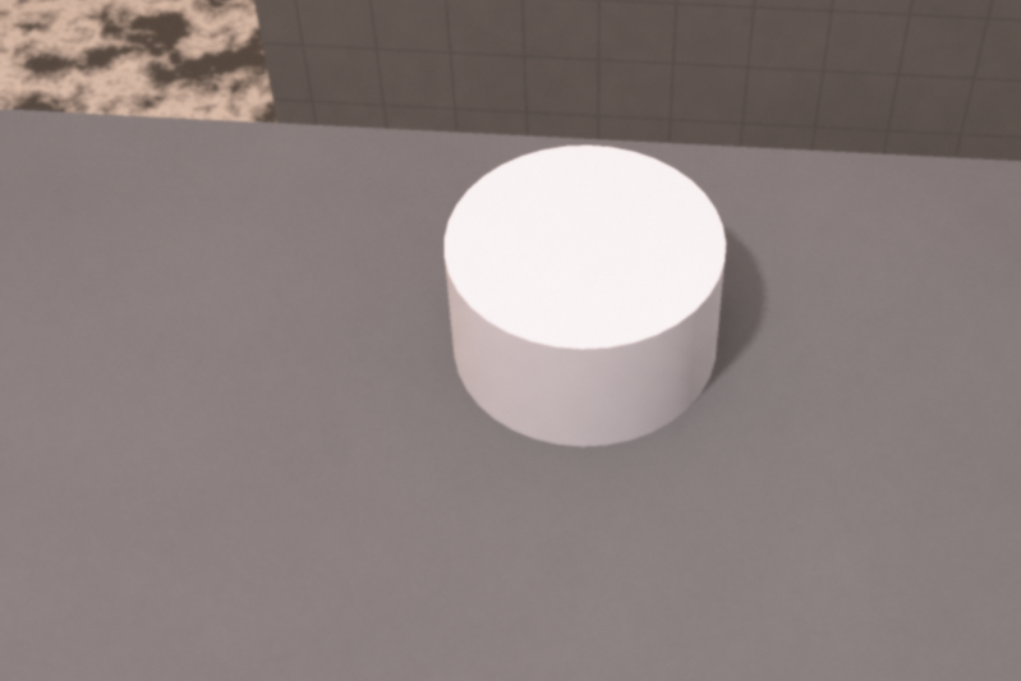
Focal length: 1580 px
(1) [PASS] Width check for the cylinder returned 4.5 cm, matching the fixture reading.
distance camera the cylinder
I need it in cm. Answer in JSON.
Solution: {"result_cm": 26}
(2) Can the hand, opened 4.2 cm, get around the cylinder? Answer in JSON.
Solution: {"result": false}
